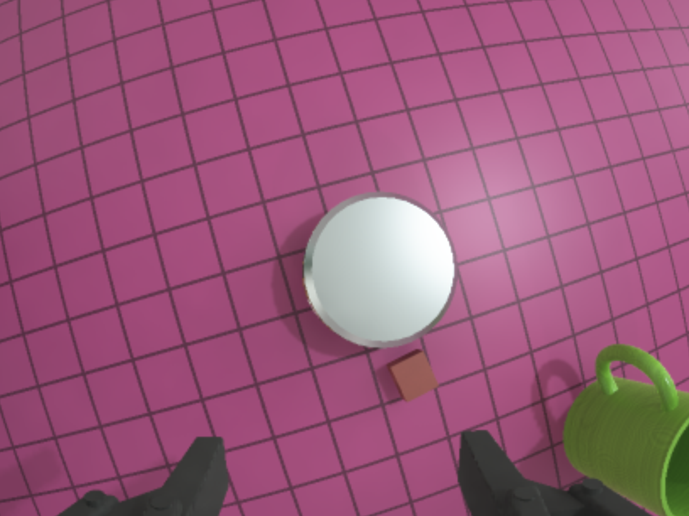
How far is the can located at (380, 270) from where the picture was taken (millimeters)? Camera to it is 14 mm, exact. It looks closer to 277 mm, so I'd double-check that 14 mm.
